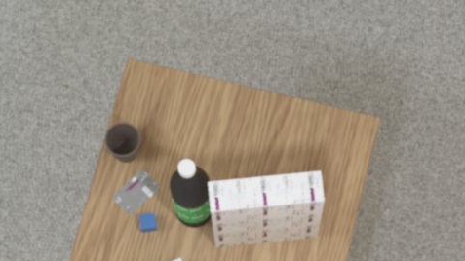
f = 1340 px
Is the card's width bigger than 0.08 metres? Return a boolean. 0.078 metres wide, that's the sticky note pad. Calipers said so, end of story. false
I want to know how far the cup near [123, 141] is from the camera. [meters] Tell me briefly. 2.71 metres from the camera.
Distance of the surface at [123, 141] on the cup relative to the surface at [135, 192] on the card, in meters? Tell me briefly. ~0.11 metres
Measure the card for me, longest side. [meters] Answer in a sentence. I'd say 0.08 metres.
